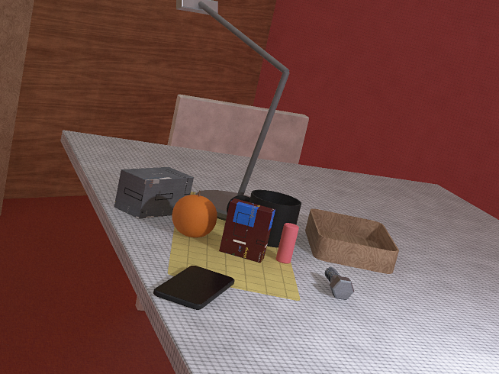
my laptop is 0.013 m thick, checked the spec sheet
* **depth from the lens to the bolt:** 1.43 m
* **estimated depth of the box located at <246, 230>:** 1.52 m
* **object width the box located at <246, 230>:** 0.07 m
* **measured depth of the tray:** 1.79 m
